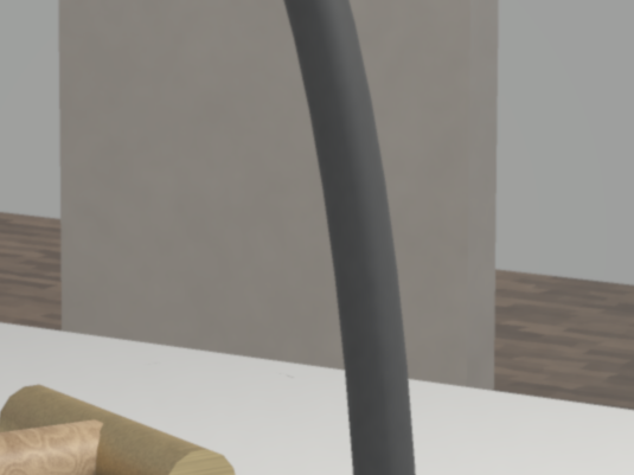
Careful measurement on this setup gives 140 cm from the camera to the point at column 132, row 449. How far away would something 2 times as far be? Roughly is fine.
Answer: 280 cm
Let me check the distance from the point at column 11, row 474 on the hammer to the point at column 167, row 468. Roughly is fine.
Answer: 7 cm
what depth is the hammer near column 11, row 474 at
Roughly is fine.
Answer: 140 cm
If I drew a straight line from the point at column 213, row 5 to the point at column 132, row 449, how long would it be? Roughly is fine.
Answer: 341 cm
